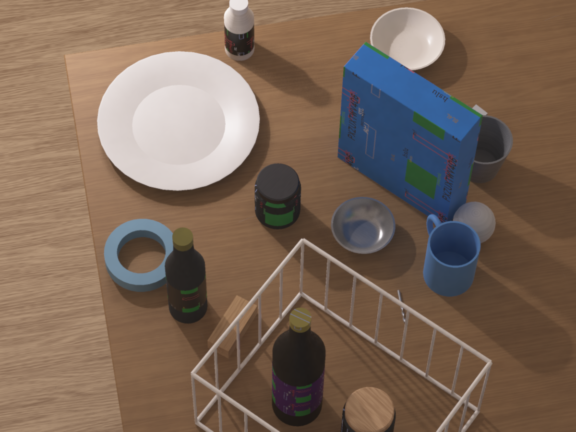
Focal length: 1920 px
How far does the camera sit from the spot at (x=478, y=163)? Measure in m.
Approx. 3 m.
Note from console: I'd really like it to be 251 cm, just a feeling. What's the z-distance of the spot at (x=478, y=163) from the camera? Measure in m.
Approx. 3 m.
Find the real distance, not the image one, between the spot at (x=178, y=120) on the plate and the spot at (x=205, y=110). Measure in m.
Approx. 0.05 m.
